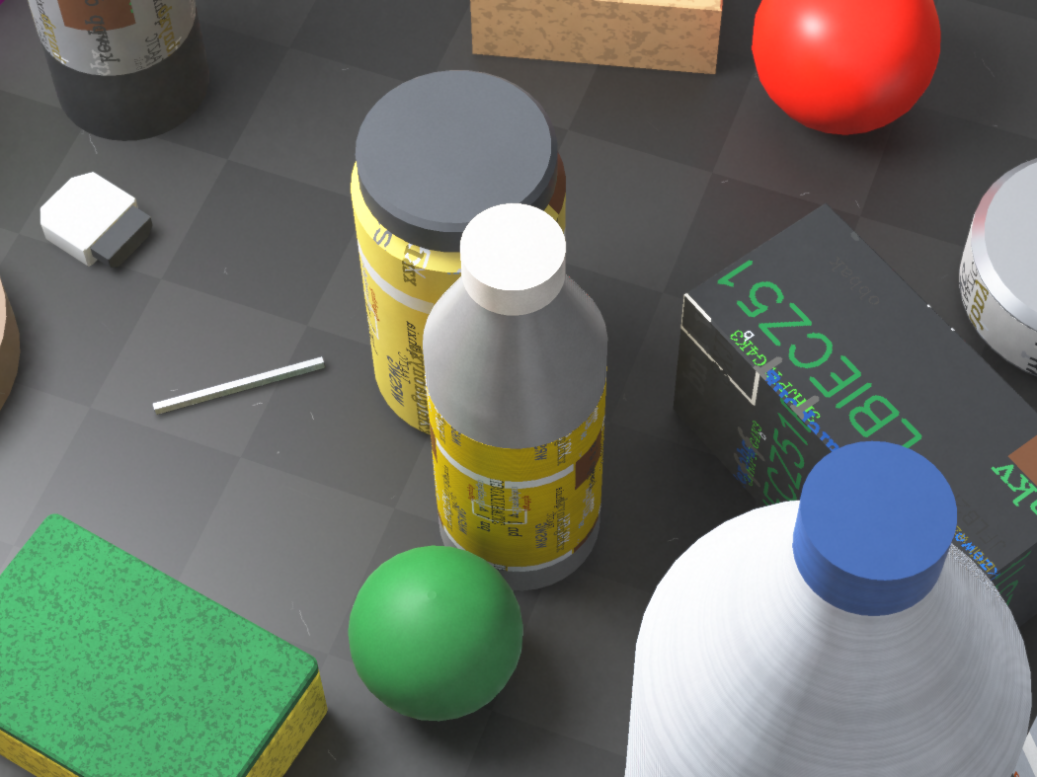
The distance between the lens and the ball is 27in.
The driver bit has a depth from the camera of 31in.
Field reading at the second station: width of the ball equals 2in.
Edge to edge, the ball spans 2in.
